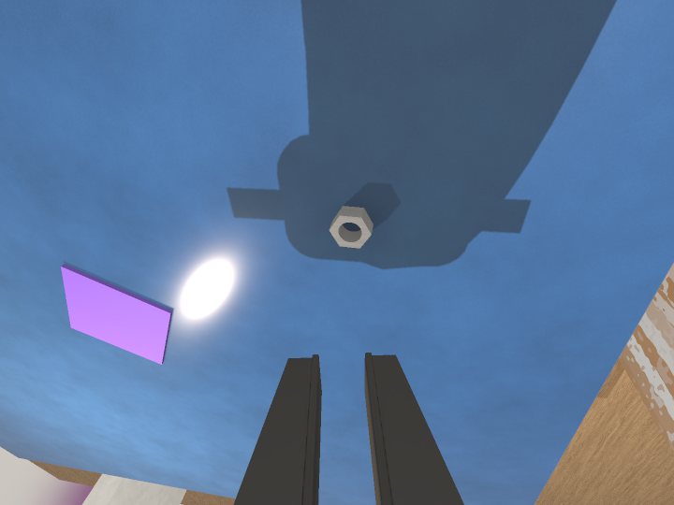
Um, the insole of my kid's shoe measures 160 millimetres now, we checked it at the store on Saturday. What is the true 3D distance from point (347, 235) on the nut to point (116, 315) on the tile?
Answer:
219 millimetres
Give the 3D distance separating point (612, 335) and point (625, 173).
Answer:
105 millimetres
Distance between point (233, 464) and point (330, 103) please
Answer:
487 millimetres
